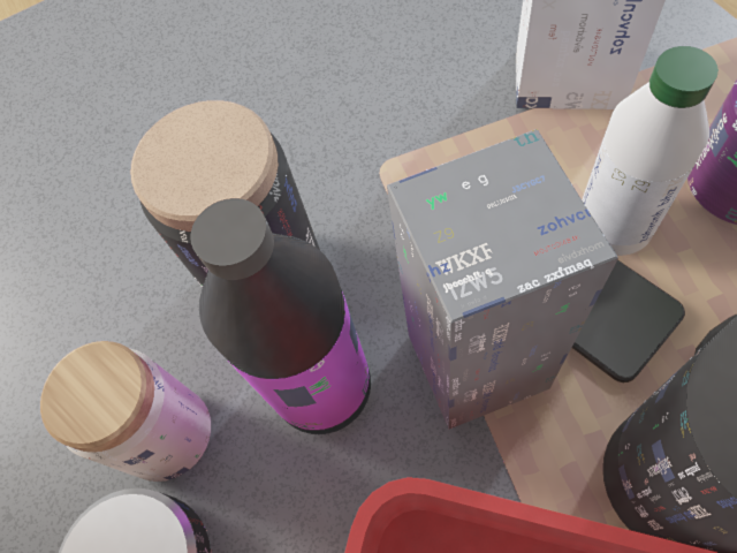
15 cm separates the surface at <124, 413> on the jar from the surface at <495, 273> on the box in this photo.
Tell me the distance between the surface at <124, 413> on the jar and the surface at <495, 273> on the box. 15 cm
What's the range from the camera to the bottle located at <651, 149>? 26 cm
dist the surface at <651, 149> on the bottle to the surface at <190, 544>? 24.9 cm
